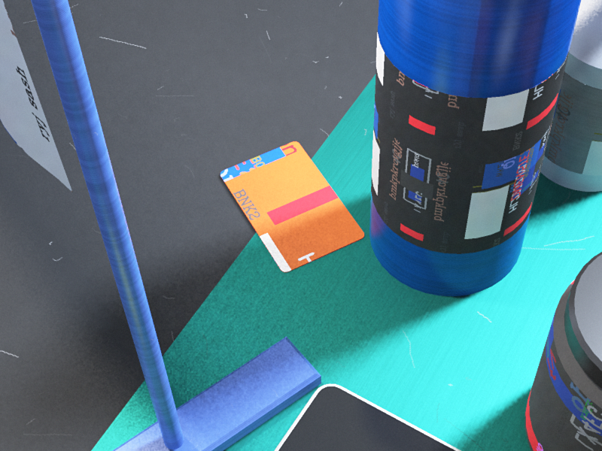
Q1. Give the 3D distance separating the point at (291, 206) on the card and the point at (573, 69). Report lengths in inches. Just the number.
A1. 7

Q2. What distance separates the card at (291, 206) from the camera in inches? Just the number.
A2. 24

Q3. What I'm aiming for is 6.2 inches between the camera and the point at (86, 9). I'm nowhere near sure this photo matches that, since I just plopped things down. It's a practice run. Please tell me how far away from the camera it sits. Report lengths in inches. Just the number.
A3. 28.6

